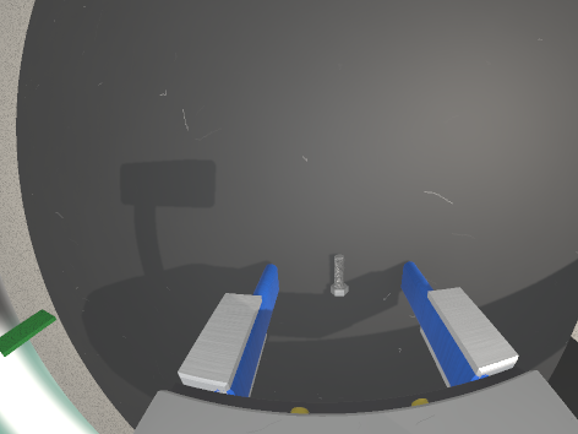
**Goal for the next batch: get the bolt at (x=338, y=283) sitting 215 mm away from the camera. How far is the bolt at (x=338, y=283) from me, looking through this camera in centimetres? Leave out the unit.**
15

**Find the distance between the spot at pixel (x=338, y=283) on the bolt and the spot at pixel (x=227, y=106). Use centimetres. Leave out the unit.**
12.4

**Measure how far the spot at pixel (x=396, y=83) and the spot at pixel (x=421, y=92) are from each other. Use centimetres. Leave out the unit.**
1.6

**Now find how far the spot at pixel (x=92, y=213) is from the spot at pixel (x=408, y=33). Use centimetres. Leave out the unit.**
27.3

